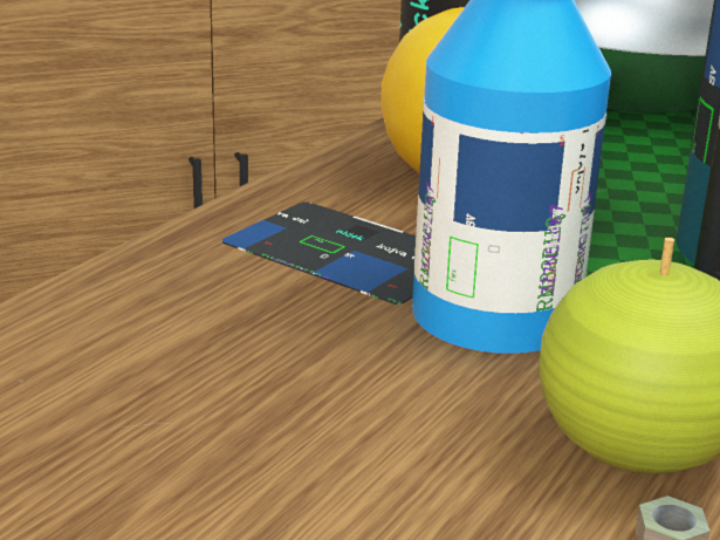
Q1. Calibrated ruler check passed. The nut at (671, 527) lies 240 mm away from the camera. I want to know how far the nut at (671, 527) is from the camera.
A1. 240 mm

